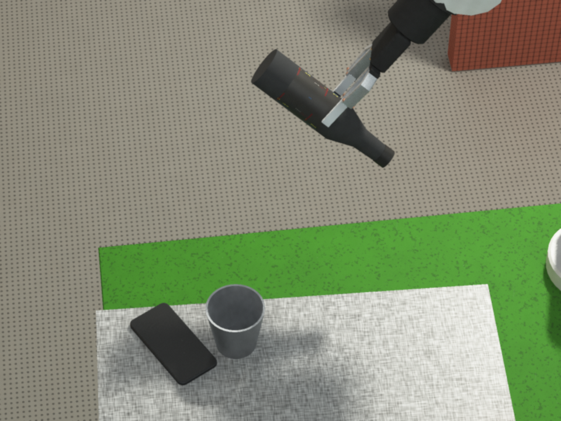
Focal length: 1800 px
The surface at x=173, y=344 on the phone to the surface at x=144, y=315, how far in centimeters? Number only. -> 7
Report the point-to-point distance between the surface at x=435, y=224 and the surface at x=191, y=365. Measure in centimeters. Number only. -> 47
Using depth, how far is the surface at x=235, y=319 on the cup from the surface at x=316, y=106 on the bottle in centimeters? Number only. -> 36
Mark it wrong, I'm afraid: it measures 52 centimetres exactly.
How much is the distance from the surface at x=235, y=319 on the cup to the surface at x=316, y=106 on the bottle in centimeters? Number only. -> 52
